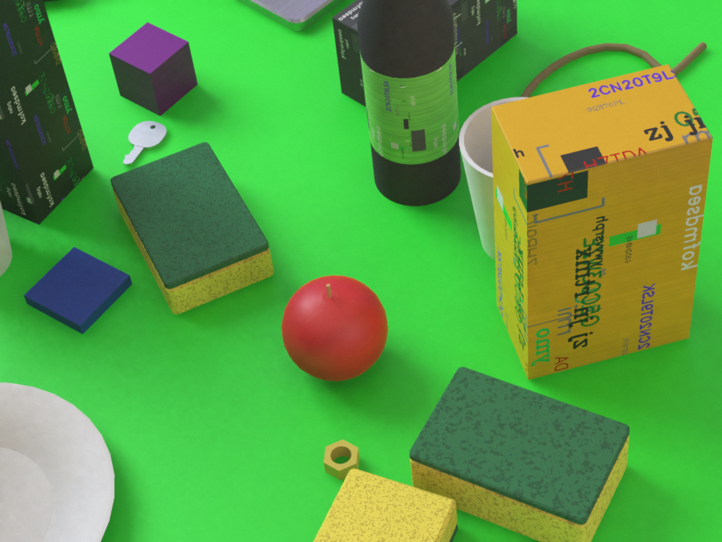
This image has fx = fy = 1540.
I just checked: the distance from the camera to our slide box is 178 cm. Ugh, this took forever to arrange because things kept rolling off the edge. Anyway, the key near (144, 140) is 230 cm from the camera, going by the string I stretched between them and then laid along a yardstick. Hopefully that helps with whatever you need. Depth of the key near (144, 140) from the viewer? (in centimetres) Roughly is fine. No need to estimate: it's 230 cm.
